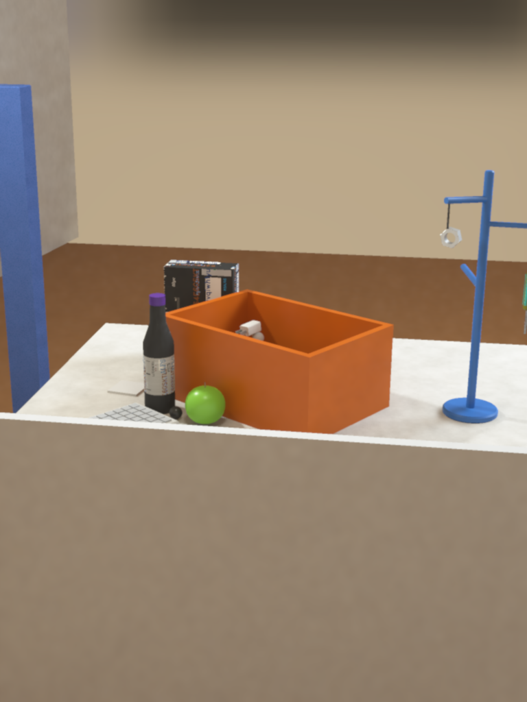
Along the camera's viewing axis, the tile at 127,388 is 2.04 m out.
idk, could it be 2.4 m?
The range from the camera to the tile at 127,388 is 2.04 m.
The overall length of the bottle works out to 0.23 m.
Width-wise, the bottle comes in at 0.06 m.
